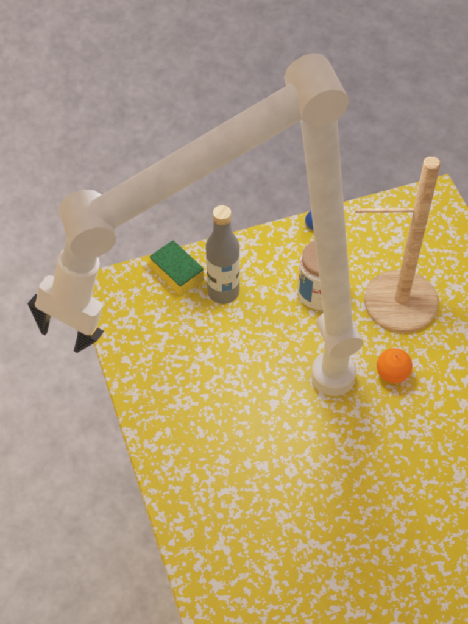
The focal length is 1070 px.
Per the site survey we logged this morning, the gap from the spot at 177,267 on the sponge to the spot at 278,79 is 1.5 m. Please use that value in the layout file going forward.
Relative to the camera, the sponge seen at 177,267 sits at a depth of 2.02 m.
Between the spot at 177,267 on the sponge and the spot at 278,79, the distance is 1.5 m.
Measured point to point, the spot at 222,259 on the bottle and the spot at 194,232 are 1.13 m apart.
